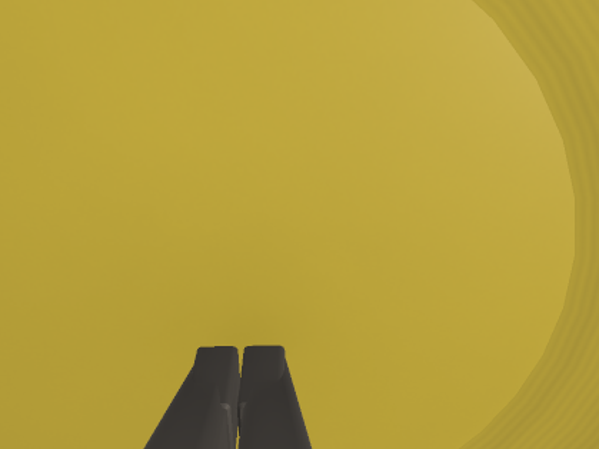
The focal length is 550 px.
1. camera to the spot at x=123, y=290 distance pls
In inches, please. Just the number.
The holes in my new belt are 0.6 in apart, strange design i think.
4.1
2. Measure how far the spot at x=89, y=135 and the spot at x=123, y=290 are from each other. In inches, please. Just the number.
1.2
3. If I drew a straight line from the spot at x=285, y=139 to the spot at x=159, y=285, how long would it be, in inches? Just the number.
1.5
